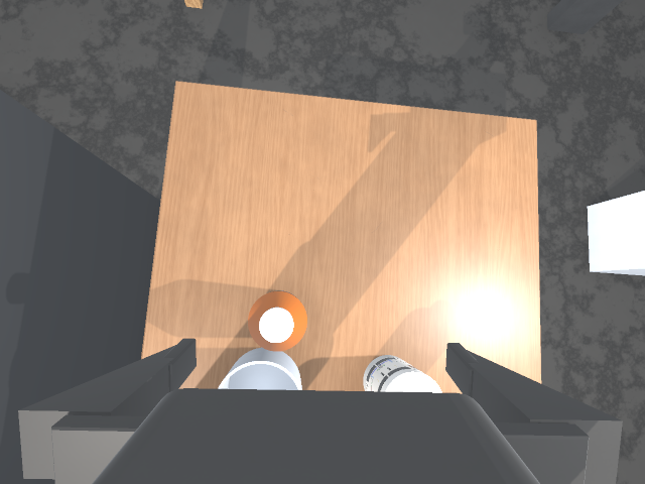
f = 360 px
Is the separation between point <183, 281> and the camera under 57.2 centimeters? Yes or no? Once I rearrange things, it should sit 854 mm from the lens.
yes
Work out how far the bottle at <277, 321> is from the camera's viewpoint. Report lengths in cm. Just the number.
31.7
